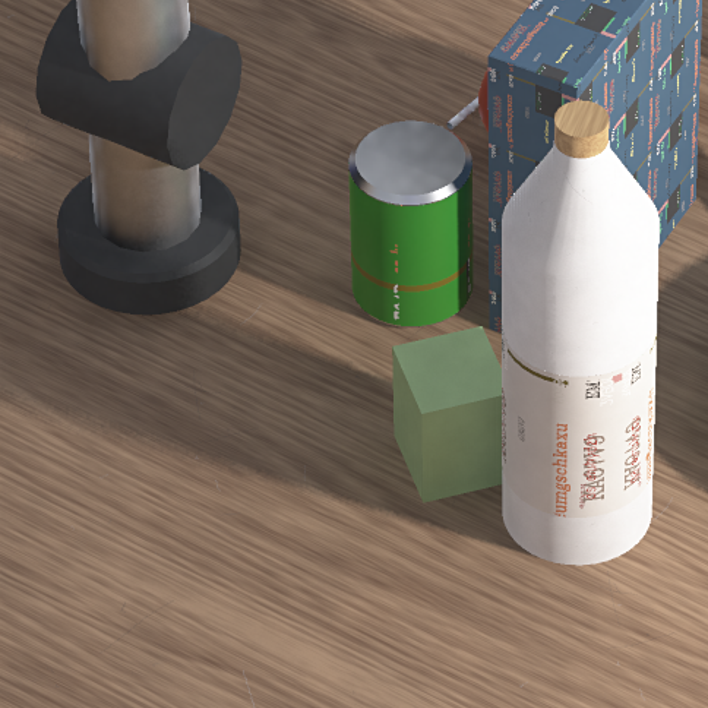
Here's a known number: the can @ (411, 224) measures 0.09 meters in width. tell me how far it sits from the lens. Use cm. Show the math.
Physical span ≈ 9.0 cm (from the question)
Edges: (350, 225), (472, 223)
Apparent span = √((472 − 350)² + (225 − 223)²) = 122 px
Focal length ≈ 5370 px
Distance = focal length × physical span ÷ apparent span = 5370 × 9.0 ÷ 122 = 396.1 cm
